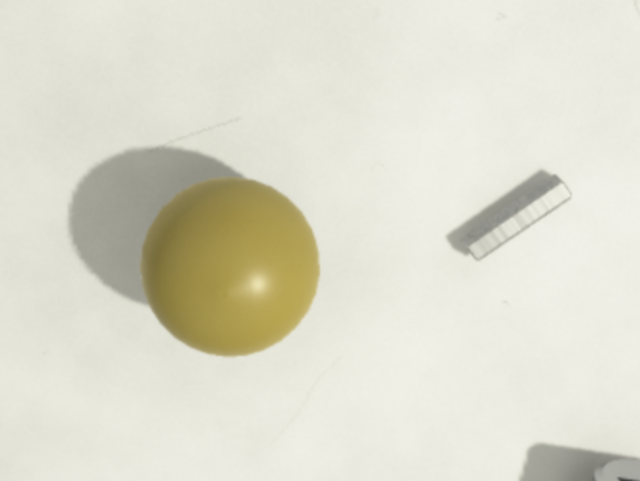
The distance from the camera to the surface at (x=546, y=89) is 10.2 inches.
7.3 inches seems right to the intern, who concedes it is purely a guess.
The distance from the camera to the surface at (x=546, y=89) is 10.2 inches.
